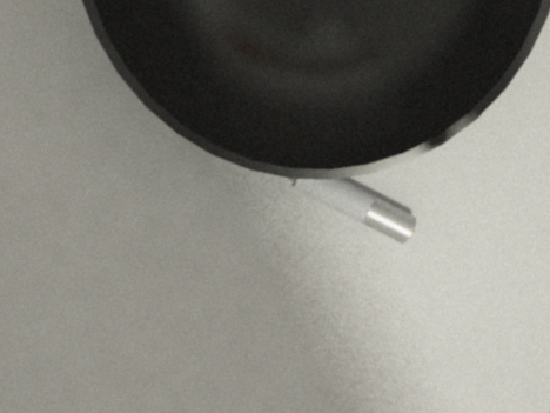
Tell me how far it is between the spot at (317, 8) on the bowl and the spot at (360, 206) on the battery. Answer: About 2.6 in apart.
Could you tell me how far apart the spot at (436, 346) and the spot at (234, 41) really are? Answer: That's roughly 5.2 in.
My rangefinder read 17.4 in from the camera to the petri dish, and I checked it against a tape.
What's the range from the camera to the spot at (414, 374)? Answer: It's roughly 11.1 in from the lens.
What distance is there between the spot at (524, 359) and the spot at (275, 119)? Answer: I'd say 5.2 in.
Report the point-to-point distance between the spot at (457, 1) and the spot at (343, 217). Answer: Close to 3.3 in.
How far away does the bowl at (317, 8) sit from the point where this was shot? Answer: 9.6 in or so.
